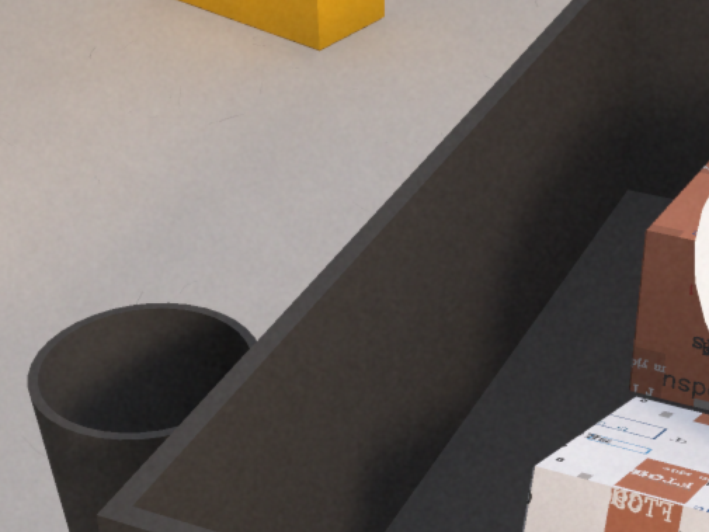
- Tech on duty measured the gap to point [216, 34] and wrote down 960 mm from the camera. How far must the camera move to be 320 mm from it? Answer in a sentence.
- That comes to 640 mm.
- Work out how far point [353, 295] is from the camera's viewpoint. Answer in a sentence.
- It's 546 mm away.
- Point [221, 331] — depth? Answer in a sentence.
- It's 546 mm away.
